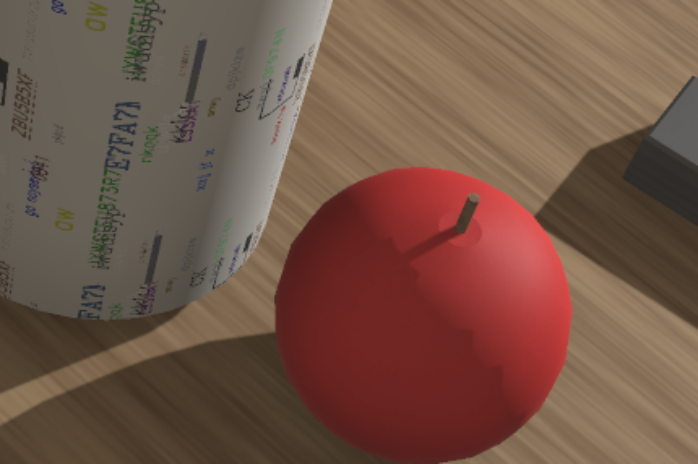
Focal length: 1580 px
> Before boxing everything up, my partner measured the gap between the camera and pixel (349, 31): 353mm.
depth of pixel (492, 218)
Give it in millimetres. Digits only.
262
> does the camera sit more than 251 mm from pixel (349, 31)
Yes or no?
yes
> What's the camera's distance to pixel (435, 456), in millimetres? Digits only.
265
